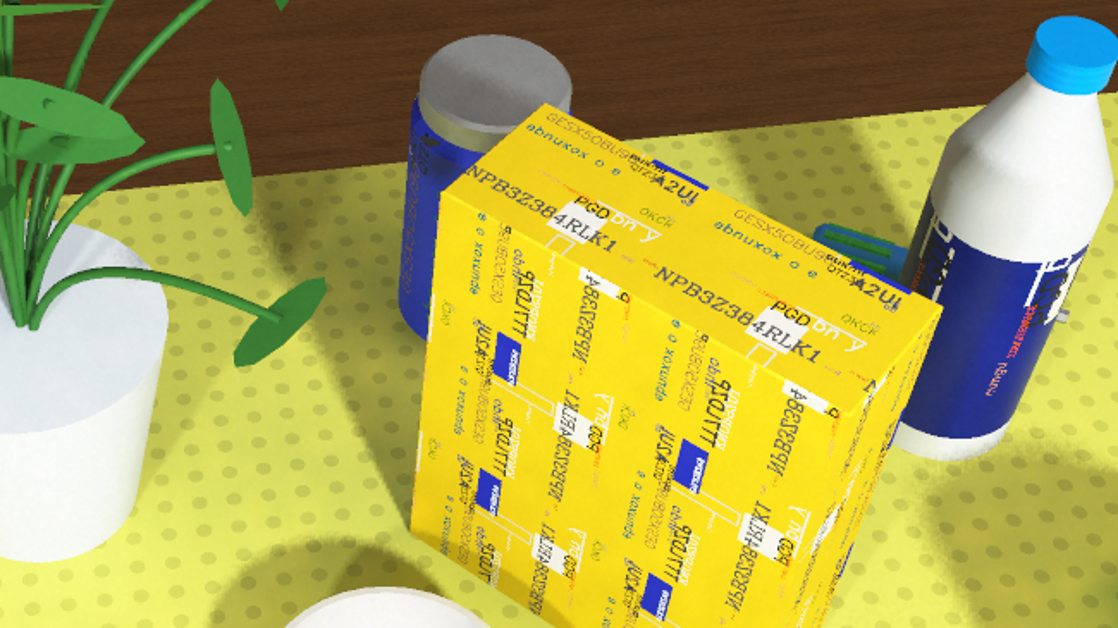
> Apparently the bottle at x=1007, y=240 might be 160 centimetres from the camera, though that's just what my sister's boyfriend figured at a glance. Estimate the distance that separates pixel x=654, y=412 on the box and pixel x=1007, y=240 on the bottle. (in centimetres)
around 18.5 centimetres
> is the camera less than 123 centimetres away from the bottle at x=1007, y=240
yes
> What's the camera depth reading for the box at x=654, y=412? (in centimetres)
around 65.6 centimetres
